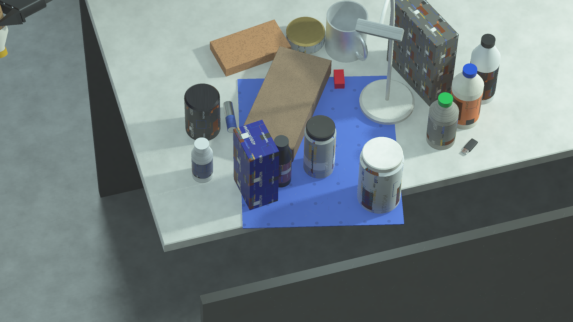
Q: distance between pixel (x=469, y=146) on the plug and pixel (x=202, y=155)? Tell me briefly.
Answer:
approx 1.9 ft
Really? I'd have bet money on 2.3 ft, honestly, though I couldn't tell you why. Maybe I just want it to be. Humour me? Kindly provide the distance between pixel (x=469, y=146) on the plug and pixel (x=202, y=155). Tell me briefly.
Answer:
Just about 1.9 ft.
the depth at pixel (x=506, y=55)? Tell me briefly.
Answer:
I'd say 14.4 ft.
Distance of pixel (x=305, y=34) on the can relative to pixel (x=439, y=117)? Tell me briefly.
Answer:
Just about 1.3 ft.
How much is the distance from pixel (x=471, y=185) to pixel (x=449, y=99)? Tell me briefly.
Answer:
roughly 3.4 ft
